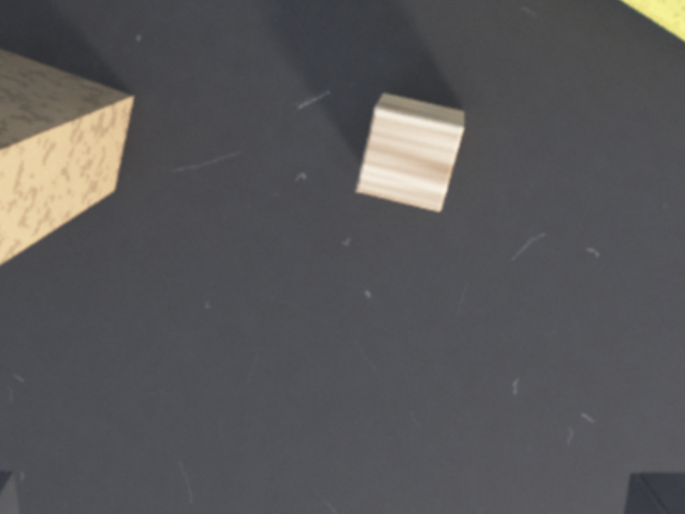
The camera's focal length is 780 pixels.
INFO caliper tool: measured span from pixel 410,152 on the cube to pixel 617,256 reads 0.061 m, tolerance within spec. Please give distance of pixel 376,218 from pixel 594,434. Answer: I get 0.083 m.
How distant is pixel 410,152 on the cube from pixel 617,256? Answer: The answer is 0.061 m.
